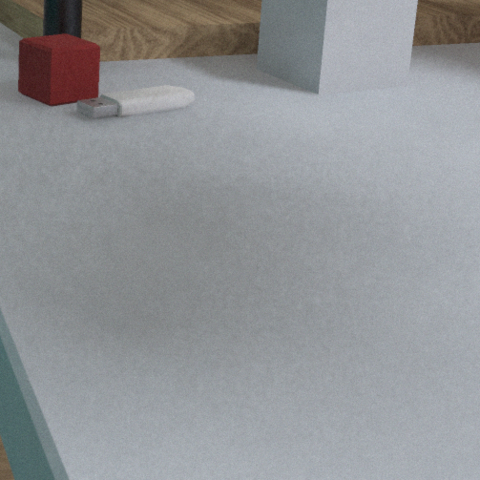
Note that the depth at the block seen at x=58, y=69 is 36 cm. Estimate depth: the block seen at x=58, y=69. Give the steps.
Depth = 36.0 cm (given)
Answer: 36.0 cm
